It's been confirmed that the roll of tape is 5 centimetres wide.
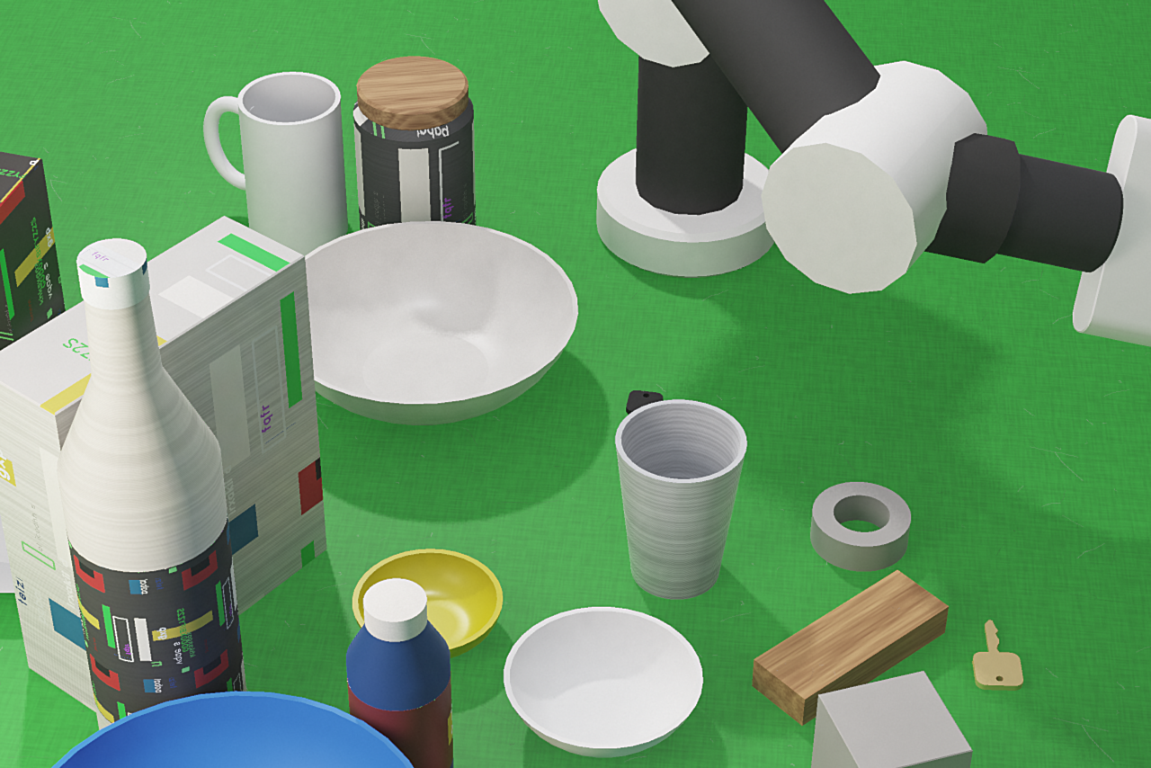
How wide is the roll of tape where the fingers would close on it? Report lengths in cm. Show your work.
Real span: about 5.0 cm, as given
No estimate is needed, so the answer is 5.0 cm.
